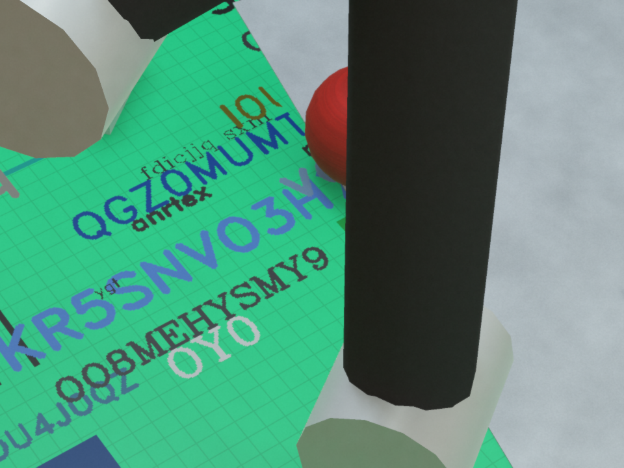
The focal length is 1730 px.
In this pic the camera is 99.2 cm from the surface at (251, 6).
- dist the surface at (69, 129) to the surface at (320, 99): 38.8 cm.
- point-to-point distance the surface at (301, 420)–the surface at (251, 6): 28.4 cm.
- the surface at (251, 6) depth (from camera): 99.2 cm.
